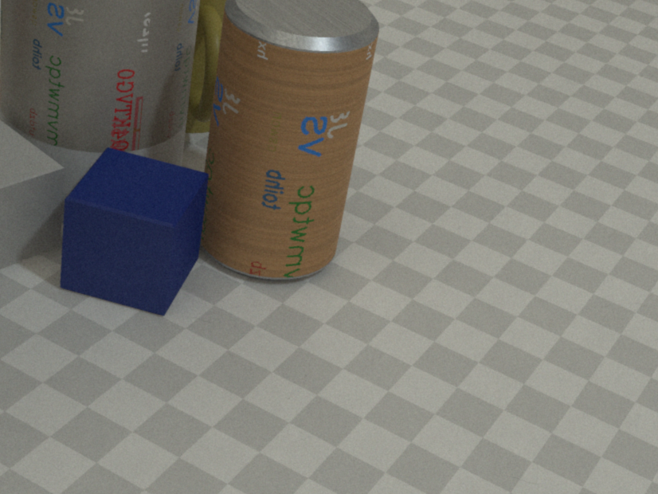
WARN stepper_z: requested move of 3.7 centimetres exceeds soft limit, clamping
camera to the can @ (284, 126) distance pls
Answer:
54.2 centimetres
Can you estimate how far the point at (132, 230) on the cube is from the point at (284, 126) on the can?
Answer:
7.6 centimetres
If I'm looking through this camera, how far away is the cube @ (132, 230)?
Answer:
53.6 centimetres
